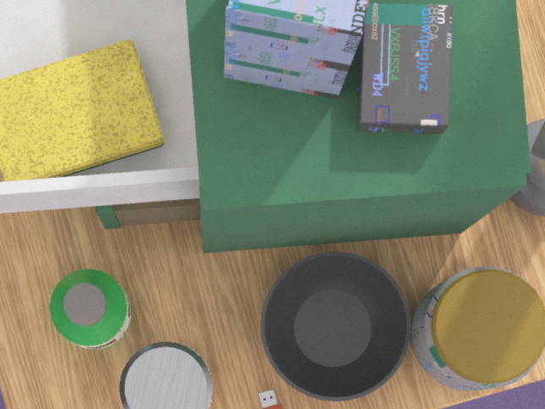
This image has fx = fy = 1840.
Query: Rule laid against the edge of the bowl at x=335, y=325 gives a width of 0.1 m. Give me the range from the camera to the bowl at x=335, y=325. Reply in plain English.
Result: The depth is 1.26 m.
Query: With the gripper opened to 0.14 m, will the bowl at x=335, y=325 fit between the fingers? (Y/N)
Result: Y.
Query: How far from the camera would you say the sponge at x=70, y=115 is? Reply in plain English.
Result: That's 1.11 m.
